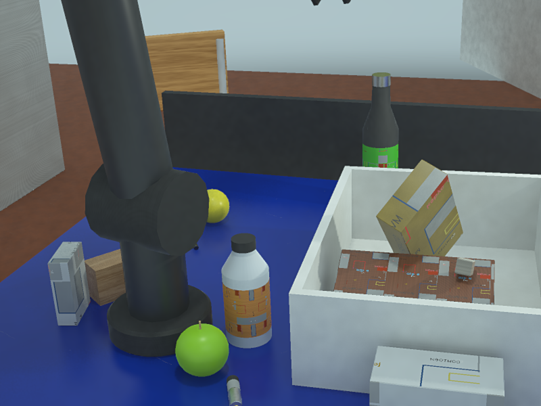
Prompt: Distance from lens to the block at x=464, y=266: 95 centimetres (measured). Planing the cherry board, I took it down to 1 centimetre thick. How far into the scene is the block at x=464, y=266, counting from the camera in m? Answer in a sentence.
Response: The block at x=464, y=266 is at a depth of 0.95 metres.

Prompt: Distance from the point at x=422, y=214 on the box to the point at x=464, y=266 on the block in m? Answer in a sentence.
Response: A straight line from the point at x=464, y=266 on the block to the point at x=422, y=214 on the box would be 0.083 metres long.

